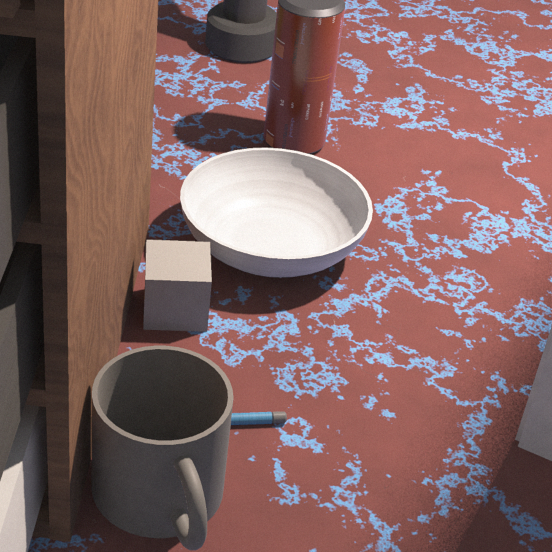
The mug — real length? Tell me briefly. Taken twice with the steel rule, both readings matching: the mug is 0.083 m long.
The stated value is 0.083 m.
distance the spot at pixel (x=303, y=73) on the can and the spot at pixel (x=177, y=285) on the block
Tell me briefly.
It comes to 0.188 m.
